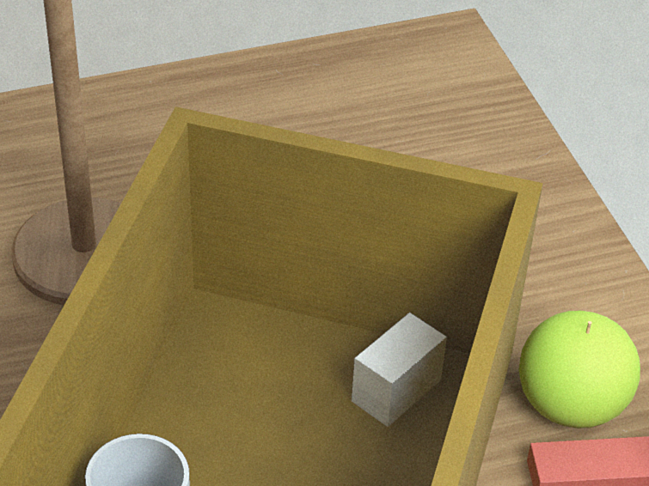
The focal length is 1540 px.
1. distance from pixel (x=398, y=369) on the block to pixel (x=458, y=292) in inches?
approx 3.1 inches
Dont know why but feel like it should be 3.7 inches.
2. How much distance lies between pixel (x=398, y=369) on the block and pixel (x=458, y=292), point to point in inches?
3.1 inches
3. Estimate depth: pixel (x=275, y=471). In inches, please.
41.8 inches, roughly.
